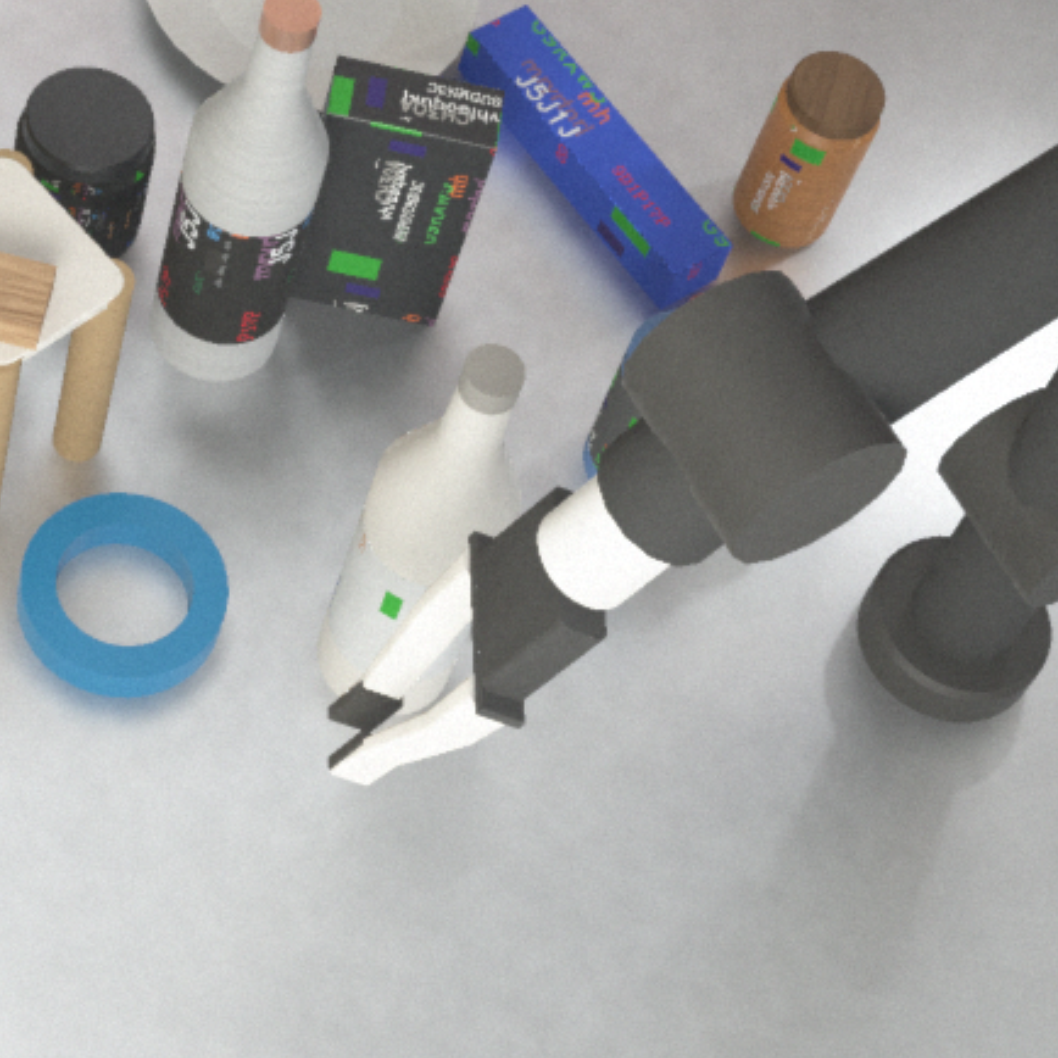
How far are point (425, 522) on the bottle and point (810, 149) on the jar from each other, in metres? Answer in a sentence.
A straight line from point (425, 522) on the bottle to point (810, 149) on the jar would be 0.43 m long.
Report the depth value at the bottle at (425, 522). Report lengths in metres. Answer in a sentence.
In camera coordinates, the bottle at (425, 522) has a depth of 1.65 m.
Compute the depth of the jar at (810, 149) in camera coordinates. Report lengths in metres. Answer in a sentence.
Relative to the camera, the jar at (810, 149) sits at a depth of 1.94 m.
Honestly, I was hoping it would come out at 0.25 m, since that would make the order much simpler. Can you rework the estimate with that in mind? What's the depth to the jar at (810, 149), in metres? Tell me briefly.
The jar at (810, 149) is at a depth of 1.94 m.
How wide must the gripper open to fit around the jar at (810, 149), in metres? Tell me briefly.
Measured across, the jar at (810, 149) comes to 0.06 m.
